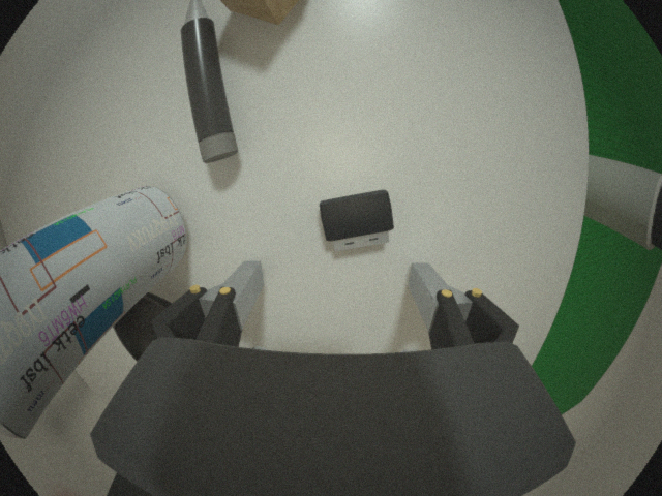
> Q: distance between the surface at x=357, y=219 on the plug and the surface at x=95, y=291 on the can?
10.9 cm
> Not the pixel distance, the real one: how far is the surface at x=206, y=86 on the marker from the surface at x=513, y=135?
15 cm
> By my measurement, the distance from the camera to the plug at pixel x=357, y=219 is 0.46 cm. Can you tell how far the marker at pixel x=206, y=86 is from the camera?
7.4 cm
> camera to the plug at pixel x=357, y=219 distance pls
Roughly 10.3 cm. The 0.46 cm figure must have the wrong number or unit.
